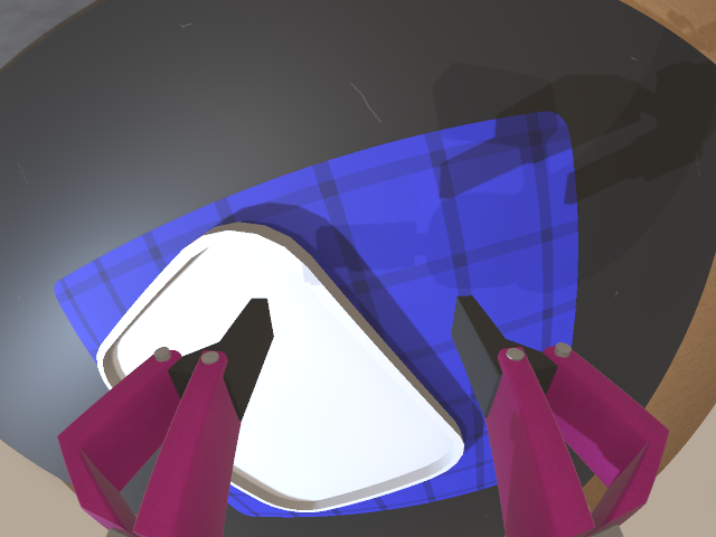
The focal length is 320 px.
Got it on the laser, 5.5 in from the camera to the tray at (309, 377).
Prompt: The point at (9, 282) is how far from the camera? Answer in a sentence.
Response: The distance from the camera to the point at (9, 282) is 4.9 in.

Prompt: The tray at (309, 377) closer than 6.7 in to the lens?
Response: Yes

